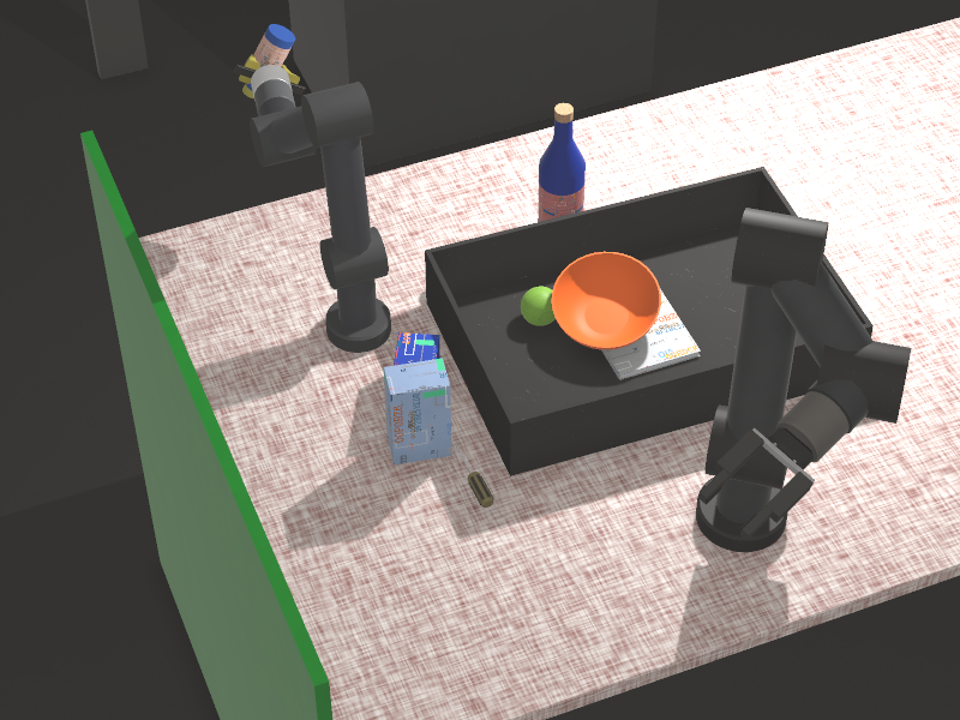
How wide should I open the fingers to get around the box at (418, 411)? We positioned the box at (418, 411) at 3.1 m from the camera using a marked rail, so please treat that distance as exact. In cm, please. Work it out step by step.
Depth ≈ 310.0 cm (from the question)
Opposite edges: (386, 413), (450, 409)
Apparent span = sqrt((450 - 386)^2 + (413 - 409)^2) = 64 px
Focal length ≈ 2080 px
True span = depth * apparent span / focal length = 310.0 * 64 / 2080 = 9.5 cm
